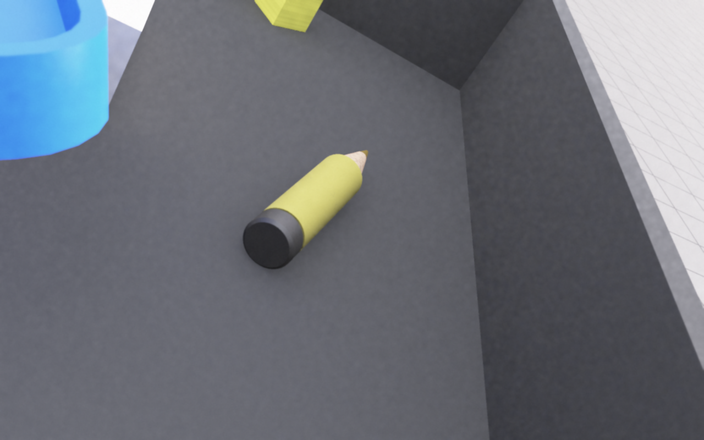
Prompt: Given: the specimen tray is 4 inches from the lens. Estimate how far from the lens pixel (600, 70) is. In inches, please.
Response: 25.7 inches

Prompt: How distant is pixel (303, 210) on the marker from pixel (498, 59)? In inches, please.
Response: 7.7 inches

